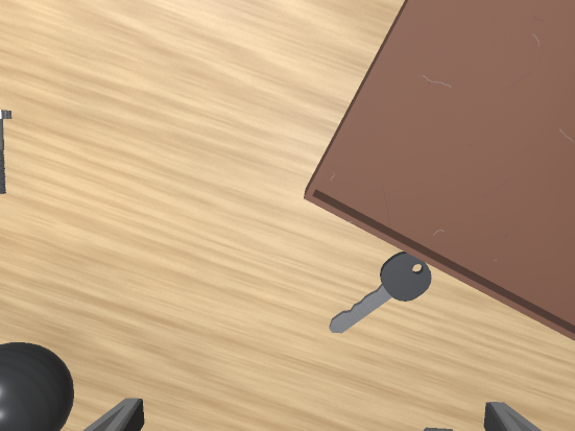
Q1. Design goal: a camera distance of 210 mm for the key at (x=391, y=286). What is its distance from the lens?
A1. The key at (x=391, y=286) has a depth from the camera of 192 mm.

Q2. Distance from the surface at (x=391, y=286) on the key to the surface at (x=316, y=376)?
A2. The direct distance between the surface at (x=391, y=286) on the key and the surface at (x=316, y=376) works out to 50 mm.

